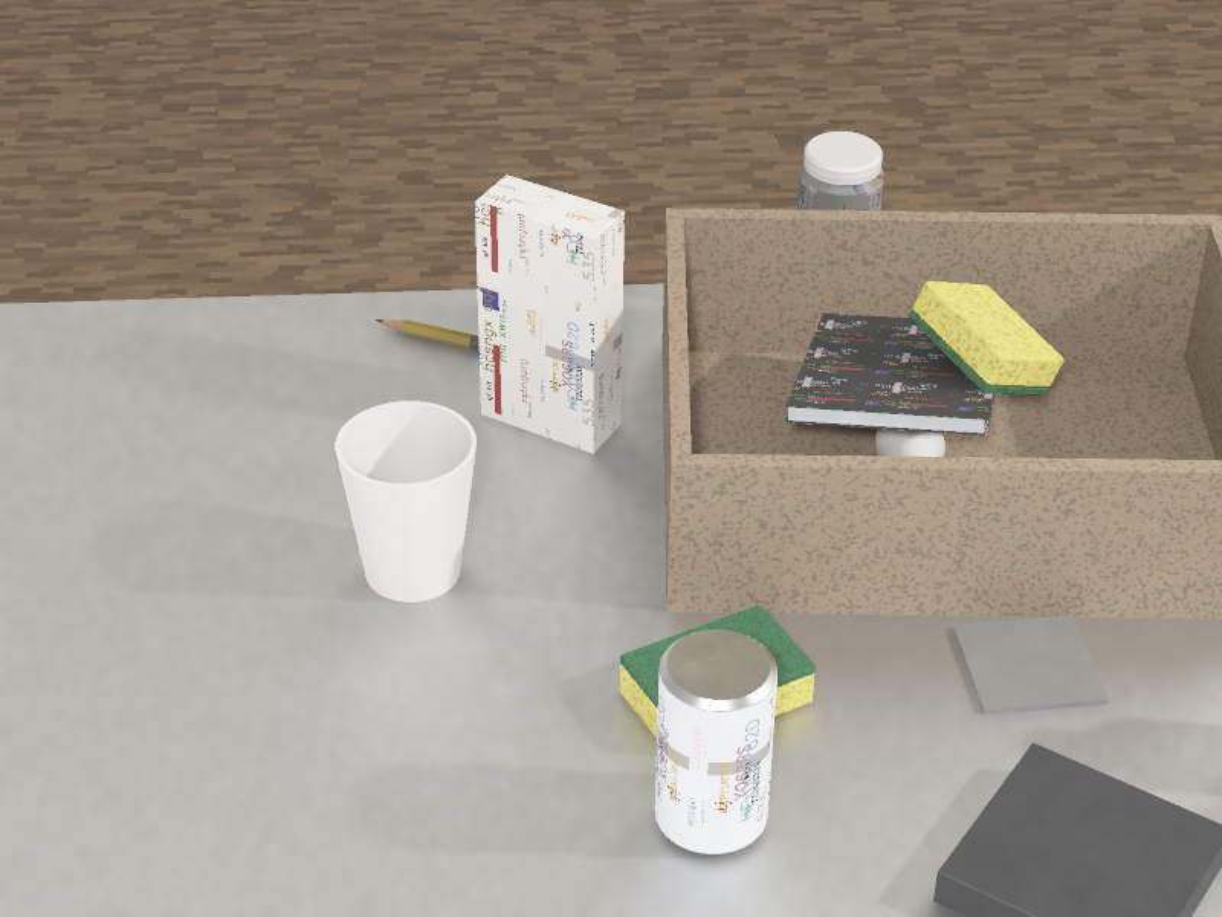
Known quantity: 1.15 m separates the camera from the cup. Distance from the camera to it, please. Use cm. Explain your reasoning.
Distance = 115.0 cm (given)
No estimate is needed, so the answer is 115.0 cm.
